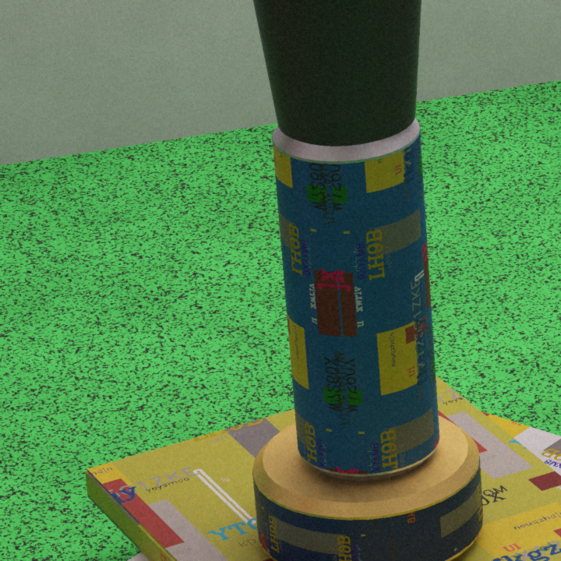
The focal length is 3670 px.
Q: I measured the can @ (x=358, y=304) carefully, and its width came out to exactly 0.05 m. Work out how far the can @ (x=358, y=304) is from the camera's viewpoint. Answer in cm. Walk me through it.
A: Real size ≈ 5.0 cm (as stated)
Opposite edges: (286, 305), (430, 296)
Size in the image = sqrt((430 - 286)^2 + (305 - 296)^2) = 144 px
Distance from the camera = focal length * real size / size in the image = 3670 * 5.0 / 144 = 127.4 cm
